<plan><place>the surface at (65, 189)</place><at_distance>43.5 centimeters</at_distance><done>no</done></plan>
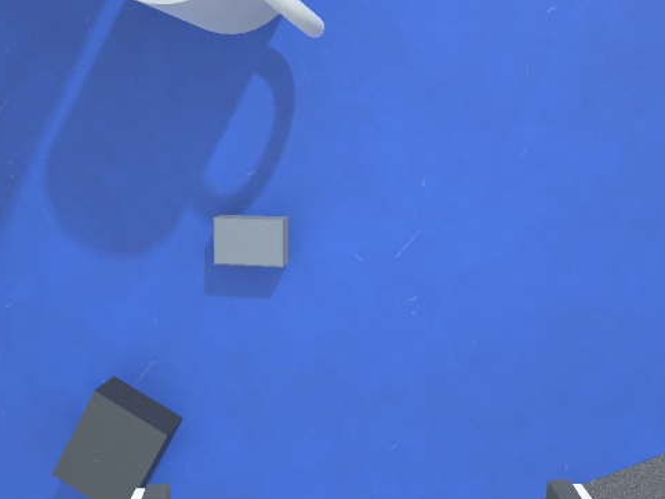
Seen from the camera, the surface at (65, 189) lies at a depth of 44.3 centimeters.
